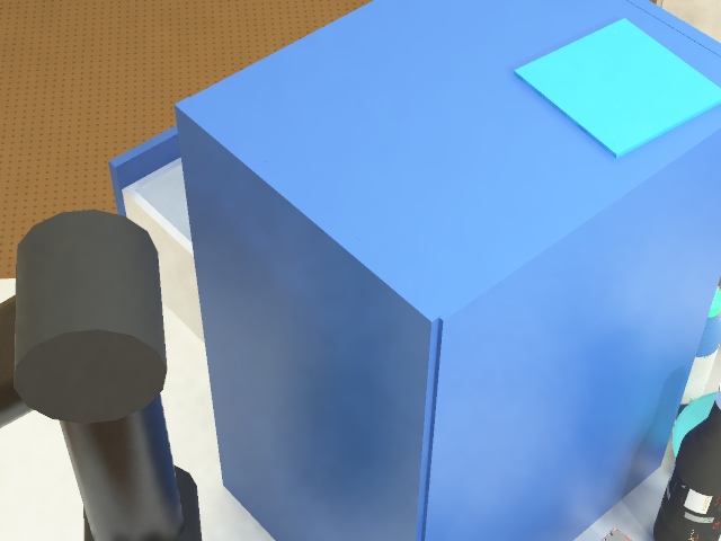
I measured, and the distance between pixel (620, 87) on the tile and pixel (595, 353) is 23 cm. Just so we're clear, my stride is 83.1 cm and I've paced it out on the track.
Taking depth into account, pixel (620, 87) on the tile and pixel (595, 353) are 23 cm apart.
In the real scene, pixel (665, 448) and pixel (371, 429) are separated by 50.4 cm, point to point.
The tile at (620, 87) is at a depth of 105.3 cm.
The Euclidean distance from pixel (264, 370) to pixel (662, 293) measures 36 cm.
